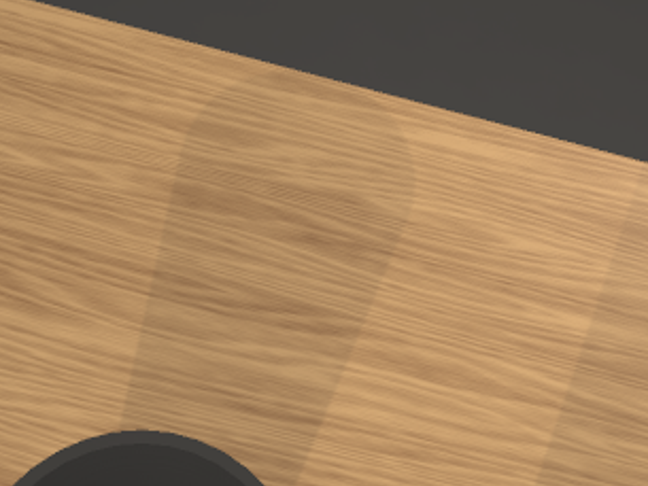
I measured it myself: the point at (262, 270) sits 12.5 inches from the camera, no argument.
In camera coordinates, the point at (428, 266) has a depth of 12.9 inches.
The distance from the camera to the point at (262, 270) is 12.5 inches.
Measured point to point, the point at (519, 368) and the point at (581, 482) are 1.8 inches apart.
